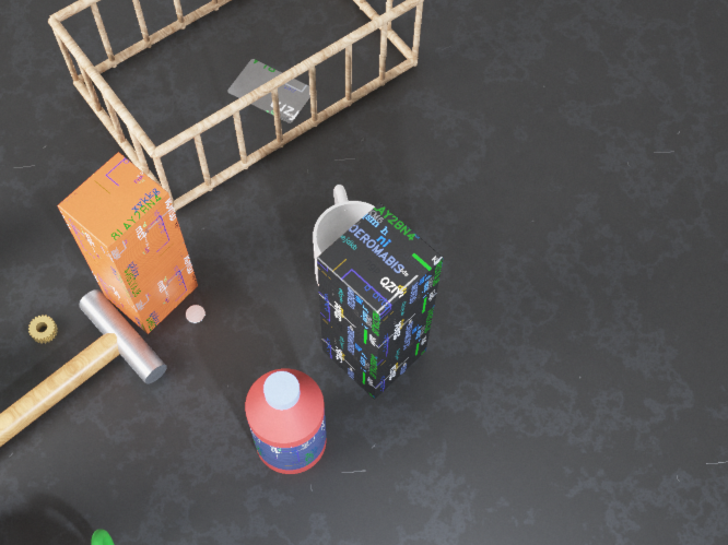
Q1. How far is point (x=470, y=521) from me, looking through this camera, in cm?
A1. I'd say 95.9 centimetres.

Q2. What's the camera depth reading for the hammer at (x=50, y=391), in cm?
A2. 98.5 centimetres, roughly.

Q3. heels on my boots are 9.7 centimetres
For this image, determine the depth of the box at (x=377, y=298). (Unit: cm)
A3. Roughly 82.8 centimetres from the viewpoint.

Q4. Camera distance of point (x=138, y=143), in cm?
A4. The camera is 105.5 centimetres from point (x=138, y=143).

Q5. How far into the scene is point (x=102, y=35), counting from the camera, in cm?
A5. The depth is 113.2 centimetres.

